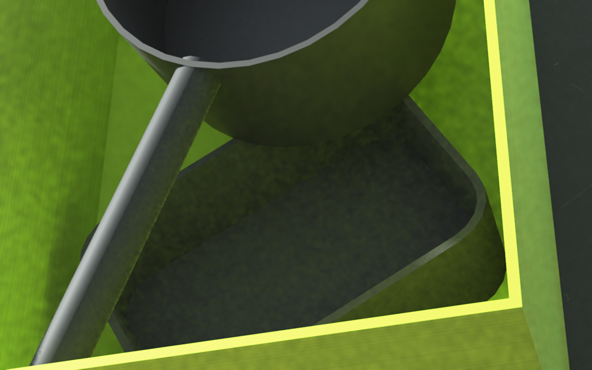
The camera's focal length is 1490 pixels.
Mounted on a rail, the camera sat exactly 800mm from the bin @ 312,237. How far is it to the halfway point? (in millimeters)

400

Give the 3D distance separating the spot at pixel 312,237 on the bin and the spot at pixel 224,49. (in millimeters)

111

